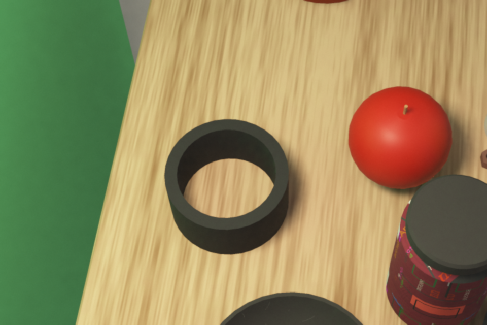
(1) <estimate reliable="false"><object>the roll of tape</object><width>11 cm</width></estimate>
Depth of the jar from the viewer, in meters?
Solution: 0.614 meters.
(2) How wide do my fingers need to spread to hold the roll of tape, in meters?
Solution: 0.093 meters.
